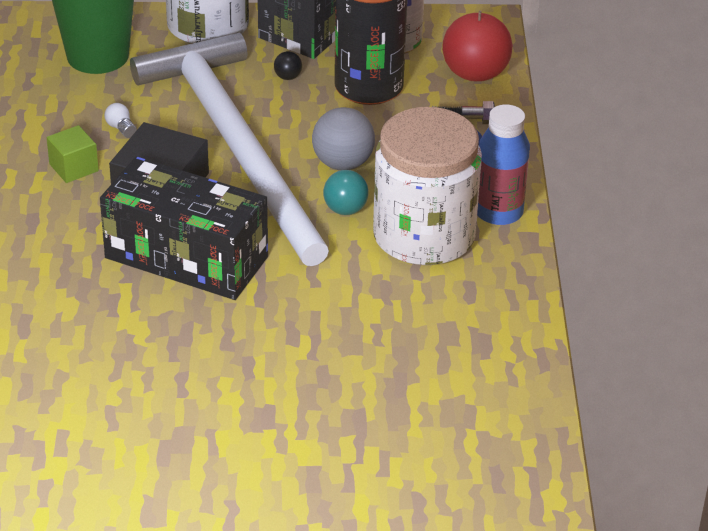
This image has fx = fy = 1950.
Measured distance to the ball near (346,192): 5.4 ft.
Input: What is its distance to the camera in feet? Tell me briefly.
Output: The ball near (346,192) sits 5.4 ft from the camera.
